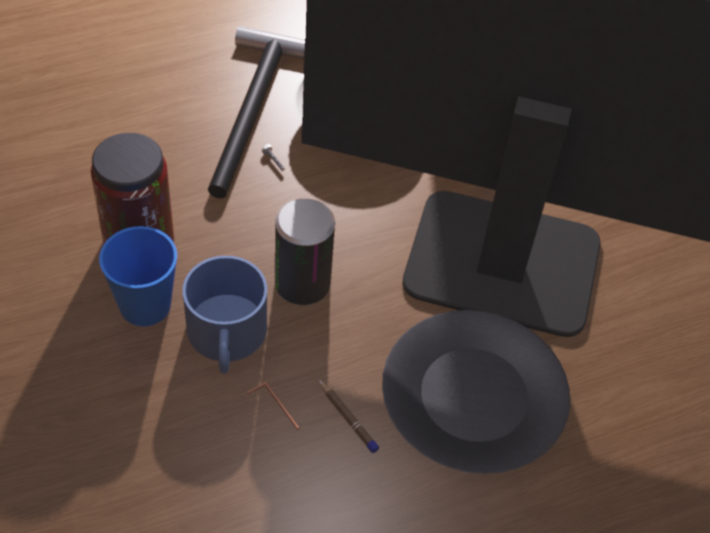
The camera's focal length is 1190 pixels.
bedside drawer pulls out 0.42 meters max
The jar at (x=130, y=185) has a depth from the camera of 1.28 meters.
